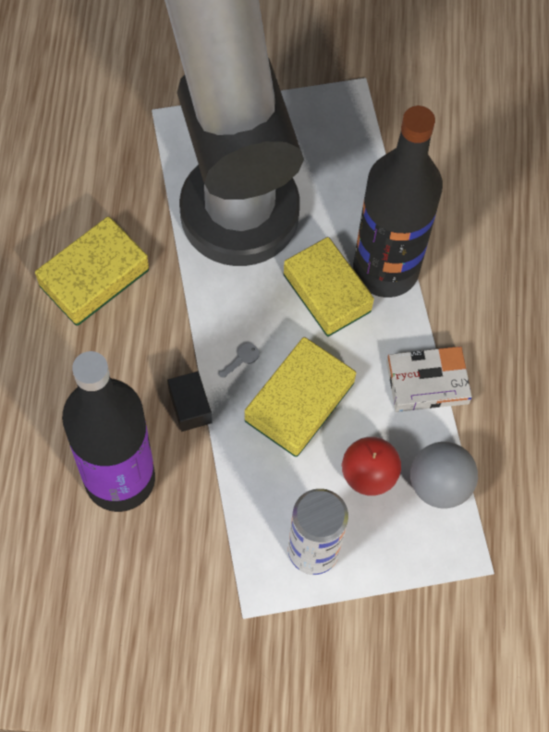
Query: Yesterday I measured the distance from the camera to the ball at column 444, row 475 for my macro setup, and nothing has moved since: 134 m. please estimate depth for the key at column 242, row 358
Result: 145 centimeters
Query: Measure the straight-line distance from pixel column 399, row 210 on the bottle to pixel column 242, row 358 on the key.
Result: 26 centimeters
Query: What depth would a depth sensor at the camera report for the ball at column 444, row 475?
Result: 134 m can't be right. It looks like about 134 centimeters.
